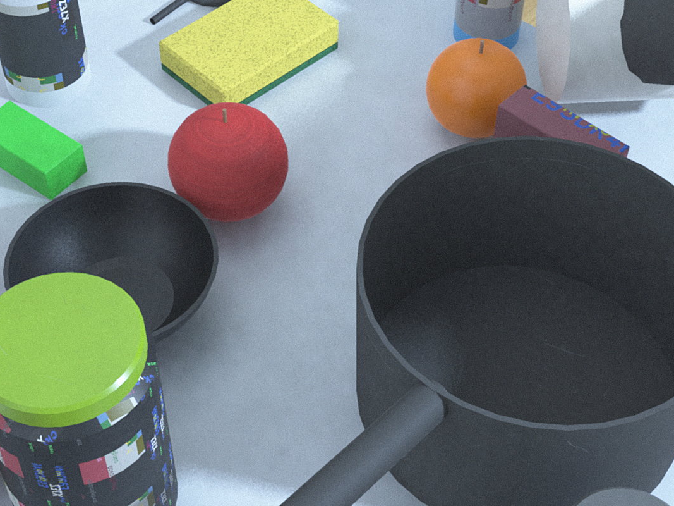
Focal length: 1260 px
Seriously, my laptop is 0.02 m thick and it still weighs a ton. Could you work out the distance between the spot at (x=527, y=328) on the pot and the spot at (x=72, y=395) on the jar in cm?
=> The vector from the spot at (x=527, y=328) on the pot to the spot at (x=72, y=395) on the jar has a length of 32 cm.
